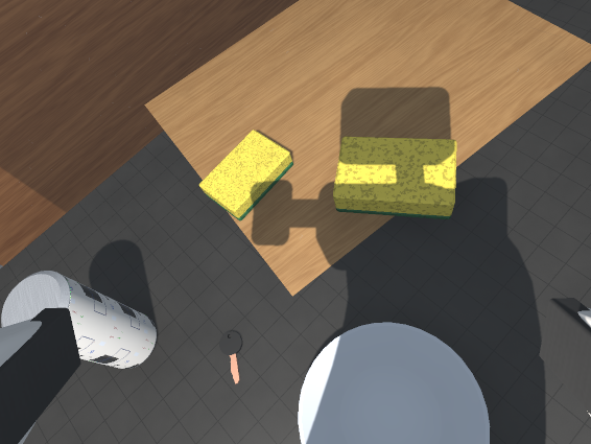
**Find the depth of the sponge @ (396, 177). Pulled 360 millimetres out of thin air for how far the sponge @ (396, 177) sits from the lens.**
401 millimetres

